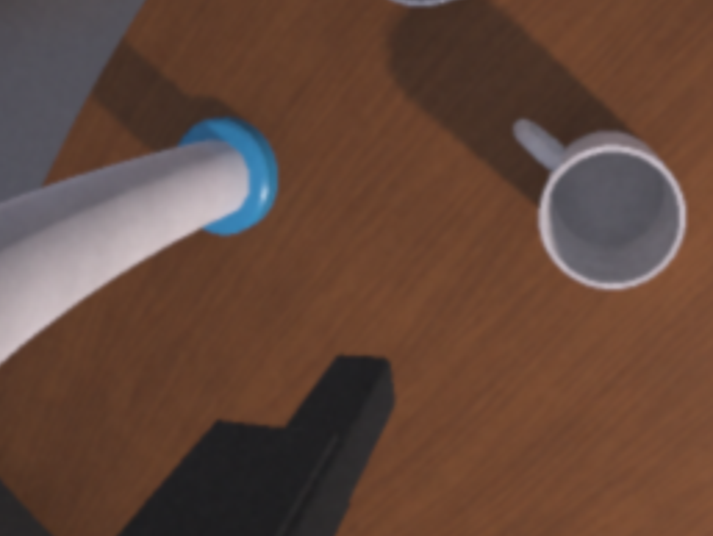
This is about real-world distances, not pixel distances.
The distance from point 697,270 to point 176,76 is 17.2 inches.
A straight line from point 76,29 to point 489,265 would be 55.5 inches long.
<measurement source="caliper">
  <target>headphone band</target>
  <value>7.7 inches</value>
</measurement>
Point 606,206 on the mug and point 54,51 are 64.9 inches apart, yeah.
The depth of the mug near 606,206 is 17.9 inches.
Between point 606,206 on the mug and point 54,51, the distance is 64.9 inches.
